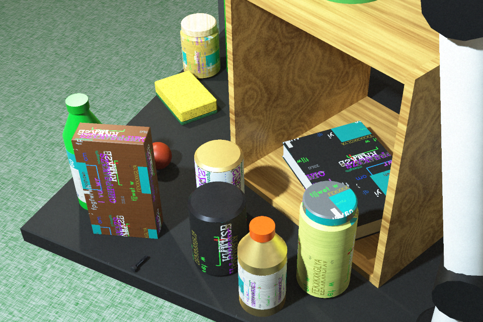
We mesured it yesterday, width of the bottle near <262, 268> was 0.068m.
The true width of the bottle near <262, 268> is 0.068m.
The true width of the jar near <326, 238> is 0.079m.
